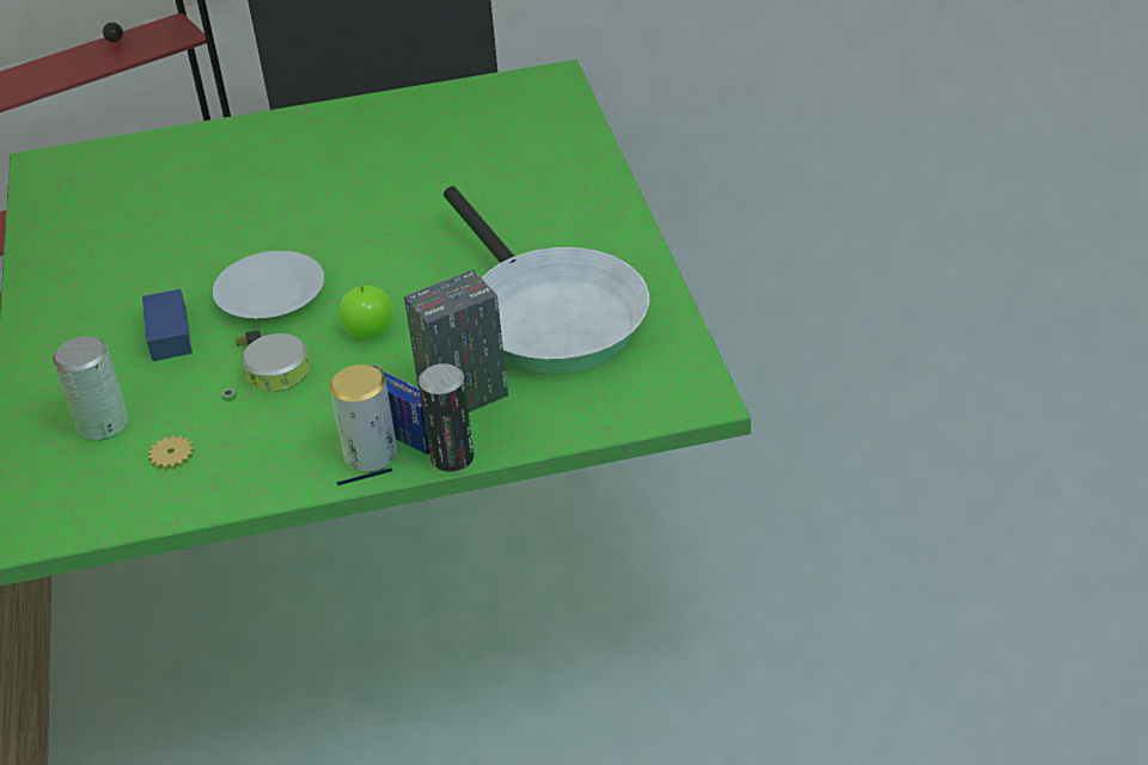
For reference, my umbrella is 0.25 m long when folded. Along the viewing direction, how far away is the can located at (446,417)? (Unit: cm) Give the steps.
Physical size ~ 5.2 cm
Edges: (424, 421), (468, 414)
Size in the image = sqrt((468 - 424)**2 + (421 - 414)**2) = 45 px
Focal length ~ 1620 px
Depth = focal length * physical size / size in the image = 1620 * 5.2 / 45 = 187.2 cm
